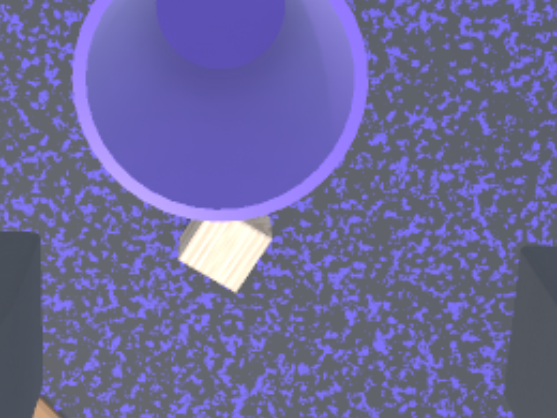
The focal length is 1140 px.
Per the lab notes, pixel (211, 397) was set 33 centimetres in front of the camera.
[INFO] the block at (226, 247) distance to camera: 29.6 centimetres
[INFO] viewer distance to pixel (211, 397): 33 centimetres
